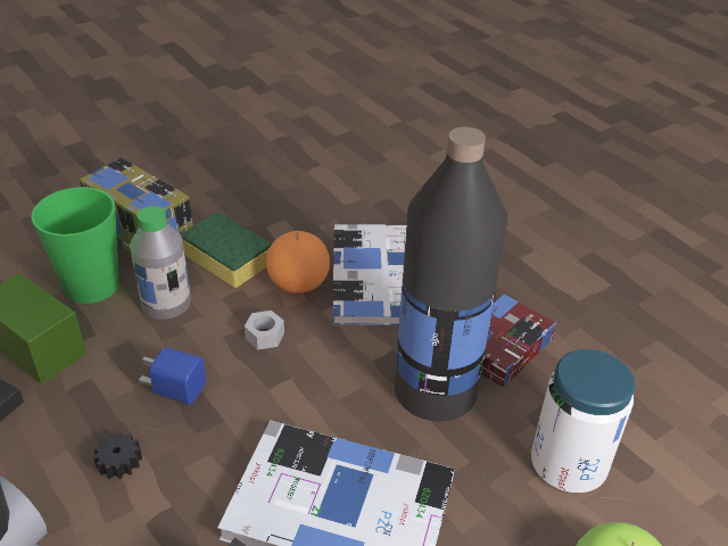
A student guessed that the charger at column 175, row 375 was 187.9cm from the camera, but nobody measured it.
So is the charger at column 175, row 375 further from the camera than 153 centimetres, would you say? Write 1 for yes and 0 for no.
0
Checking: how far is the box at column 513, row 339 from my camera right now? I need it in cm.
92
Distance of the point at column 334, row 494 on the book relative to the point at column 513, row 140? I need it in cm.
69.2
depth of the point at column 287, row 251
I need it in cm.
96.6
